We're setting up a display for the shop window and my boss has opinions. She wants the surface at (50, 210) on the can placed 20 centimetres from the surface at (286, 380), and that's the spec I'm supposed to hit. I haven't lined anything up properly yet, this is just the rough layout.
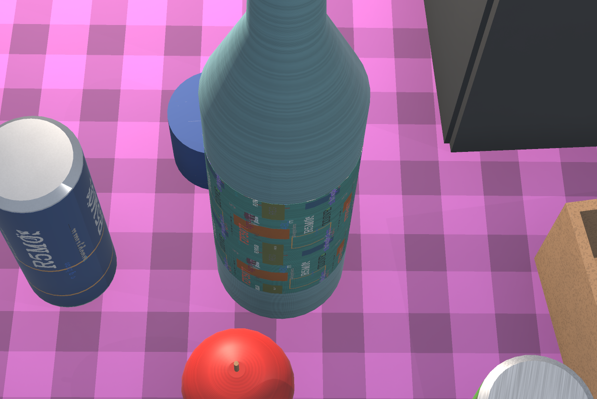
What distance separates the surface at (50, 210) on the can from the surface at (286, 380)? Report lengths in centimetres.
roughly 15.2 centimetres
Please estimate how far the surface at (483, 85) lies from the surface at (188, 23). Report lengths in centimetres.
They're about 21.6 centimetres apart.
